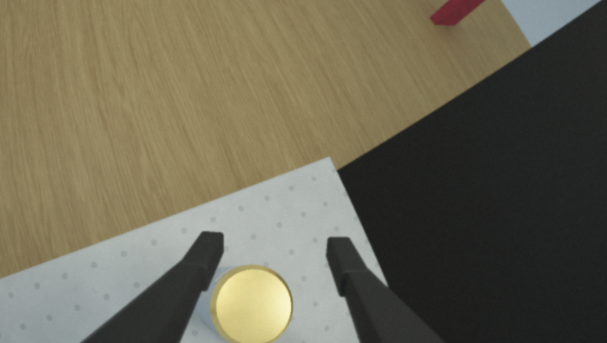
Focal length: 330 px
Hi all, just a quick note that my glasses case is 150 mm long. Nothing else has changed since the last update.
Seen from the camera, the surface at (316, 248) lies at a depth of 397 mm.
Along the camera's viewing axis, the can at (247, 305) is 223 mm out.
